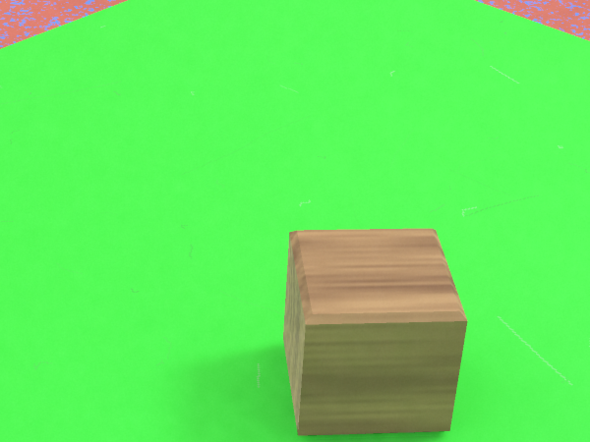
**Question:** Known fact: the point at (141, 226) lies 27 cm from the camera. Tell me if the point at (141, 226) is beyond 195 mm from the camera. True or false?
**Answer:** True.

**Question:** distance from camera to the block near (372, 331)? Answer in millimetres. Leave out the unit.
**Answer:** 206

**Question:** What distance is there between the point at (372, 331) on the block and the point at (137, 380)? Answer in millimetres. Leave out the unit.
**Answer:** 48

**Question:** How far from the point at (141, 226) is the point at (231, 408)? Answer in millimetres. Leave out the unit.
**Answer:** 60

